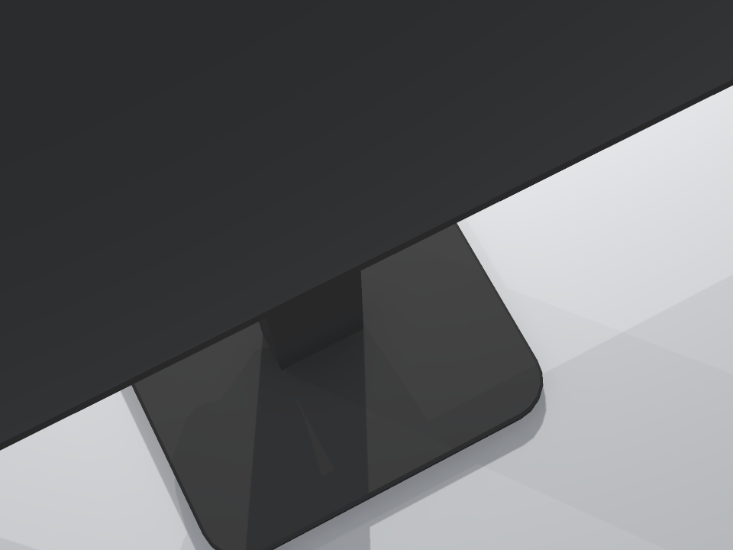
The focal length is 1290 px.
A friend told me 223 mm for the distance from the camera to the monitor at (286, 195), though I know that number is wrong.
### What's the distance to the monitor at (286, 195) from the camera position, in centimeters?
51.2

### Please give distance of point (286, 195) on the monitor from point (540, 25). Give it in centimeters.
11.8

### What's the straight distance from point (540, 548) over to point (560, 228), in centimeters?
19.8

